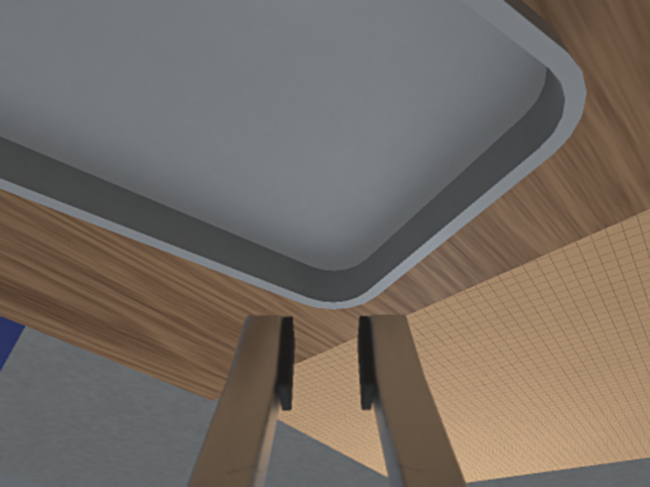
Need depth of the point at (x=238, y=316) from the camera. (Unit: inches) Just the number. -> 14
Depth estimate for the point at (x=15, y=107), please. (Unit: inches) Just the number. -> 8.7
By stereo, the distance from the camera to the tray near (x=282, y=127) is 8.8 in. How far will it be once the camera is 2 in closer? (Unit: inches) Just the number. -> 6.8
